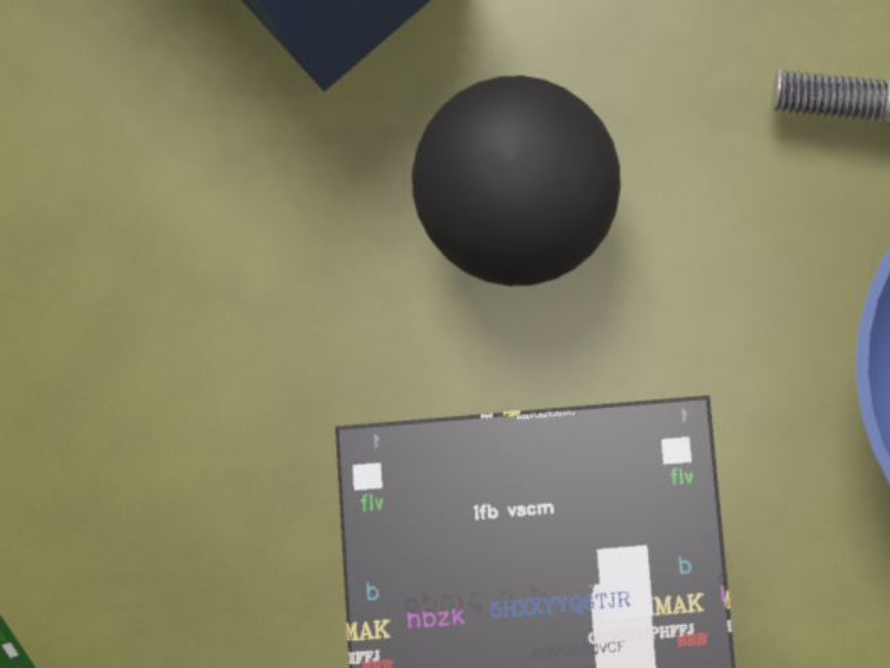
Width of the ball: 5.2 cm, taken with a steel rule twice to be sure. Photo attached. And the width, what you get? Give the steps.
True size = 5.2 cm, as given
So the width is 5.2 cm.
